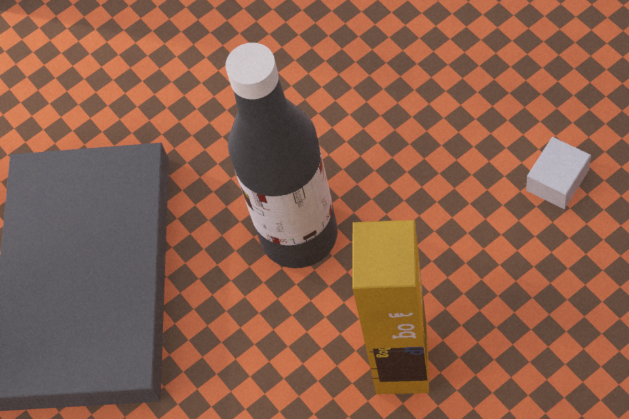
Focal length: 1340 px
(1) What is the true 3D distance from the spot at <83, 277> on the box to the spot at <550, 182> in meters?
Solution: Roughly 0.35 m.
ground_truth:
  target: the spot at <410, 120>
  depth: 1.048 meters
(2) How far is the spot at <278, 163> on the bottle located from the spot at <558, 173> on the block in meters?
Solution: I get 0.233 m.
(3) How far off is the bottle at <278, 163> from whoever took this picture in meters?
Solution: That's 0.87 m.
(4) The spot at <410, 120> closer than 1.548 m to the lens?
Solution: yes
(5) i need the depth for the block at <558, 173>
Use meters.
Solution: That's 0.984 m.
